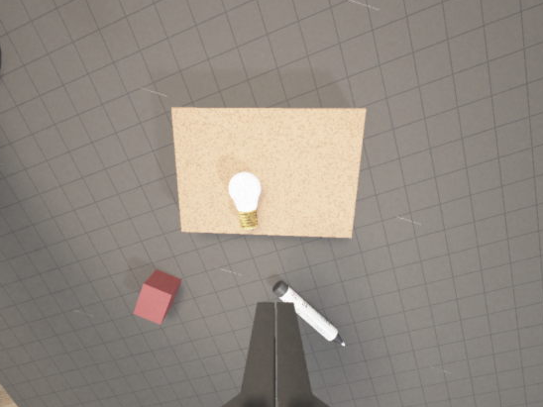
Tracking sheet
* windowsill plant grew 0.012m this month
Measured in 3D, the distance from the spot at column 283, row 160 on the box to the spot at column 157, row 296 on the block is 0.207m.
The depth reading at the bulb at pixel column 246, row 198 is 0.249m.
